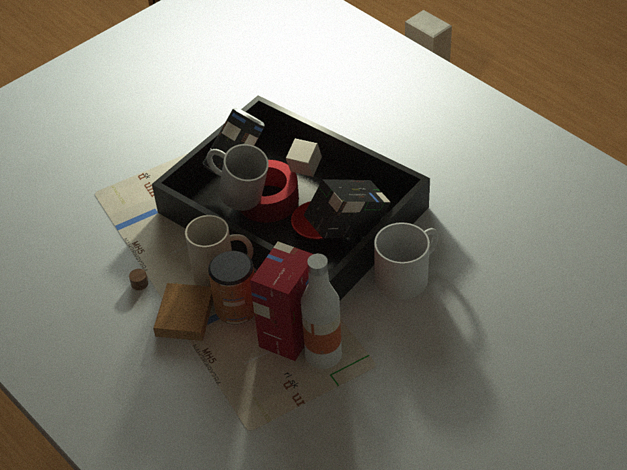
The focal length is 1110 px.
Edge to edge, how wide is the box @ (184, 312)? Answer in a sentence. Measured across, the box @ (184, 312) comes to 0.09 m.
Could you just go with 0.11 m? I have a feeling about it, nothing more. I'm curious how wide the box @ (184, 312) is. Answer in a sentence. The box @ (184, 312) measures 0.09 m across.
